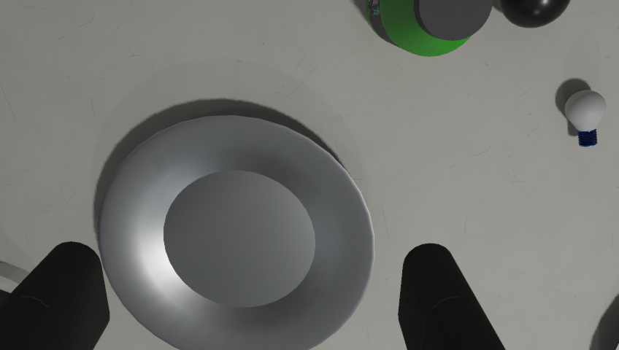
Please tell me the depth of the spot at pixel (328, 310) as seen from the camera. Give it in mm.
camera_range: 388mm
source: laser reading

388mm

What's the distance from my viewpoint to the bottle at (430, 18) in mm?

~195mm

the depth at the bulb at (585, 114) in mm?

~320mm

